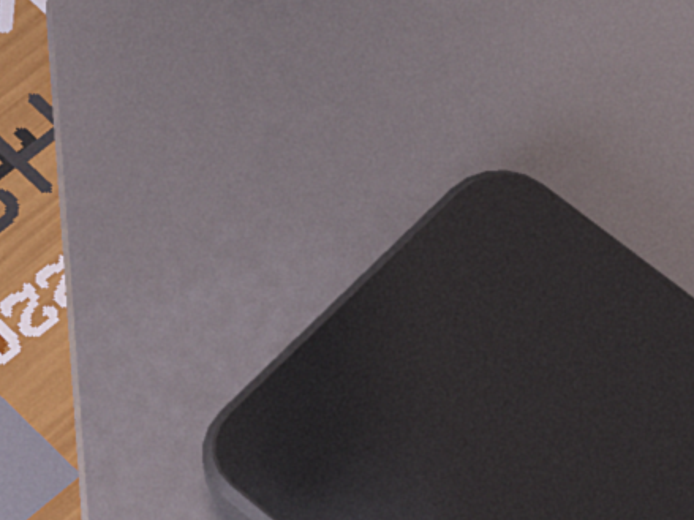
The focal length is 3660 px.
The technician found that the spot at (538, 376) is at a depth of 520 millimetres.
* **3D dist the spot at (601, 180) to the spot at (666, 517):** 61 millimetres.
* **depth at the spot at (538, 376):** 520 millimetres.
